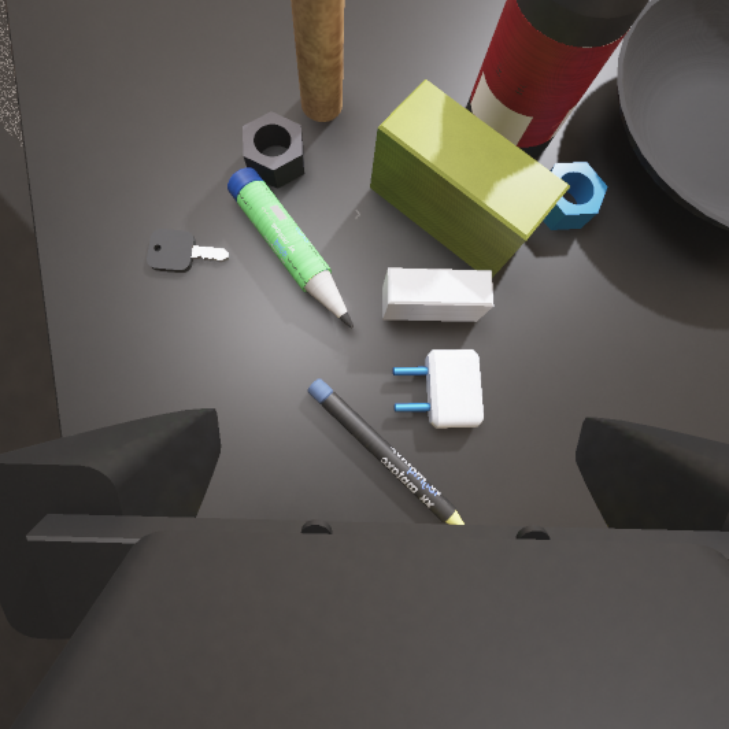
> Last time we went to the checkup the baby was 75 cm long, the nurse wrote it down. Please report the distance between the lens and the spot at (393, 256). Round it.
24 cm
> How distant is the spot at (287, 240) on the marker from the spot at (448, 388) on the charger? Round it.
11 cm
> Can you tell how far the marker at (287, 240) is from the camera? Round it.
22 cm
